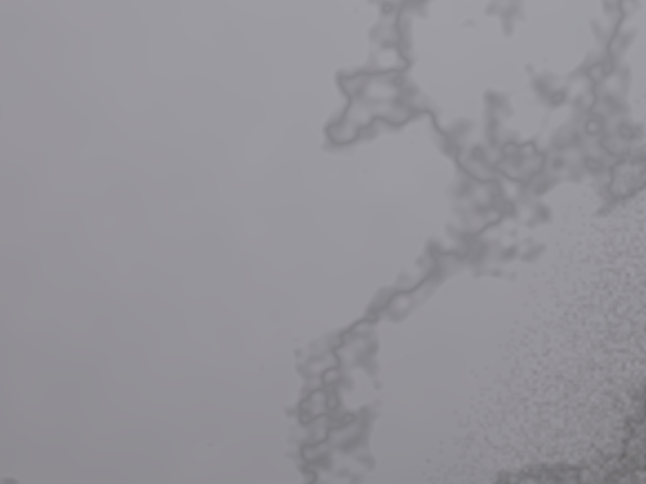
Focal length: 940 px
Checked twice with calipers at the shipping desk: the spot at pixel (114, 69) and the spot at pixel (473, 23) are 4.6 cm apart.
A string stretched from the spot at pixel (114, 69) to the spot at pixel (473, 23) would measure 4.6 cm.
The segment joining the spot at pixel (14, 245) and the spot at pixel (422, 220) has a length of 5.5 cm.
